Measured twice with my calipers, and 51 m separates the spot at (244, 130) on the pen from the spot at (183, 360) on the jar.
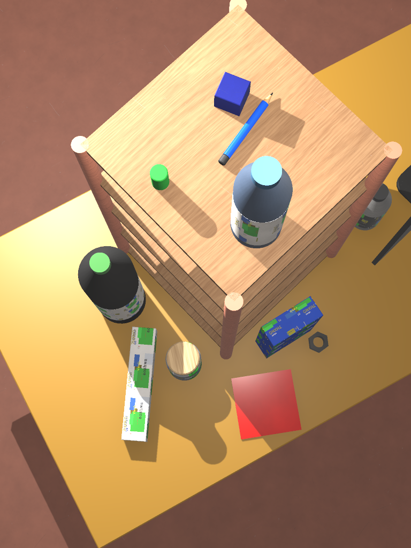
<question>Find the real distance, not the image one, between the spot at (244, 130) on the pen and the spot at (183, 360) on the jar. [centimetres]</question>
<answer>I think there's been a mix-up: it looks like 51.3cm, not 51 m.</answer>
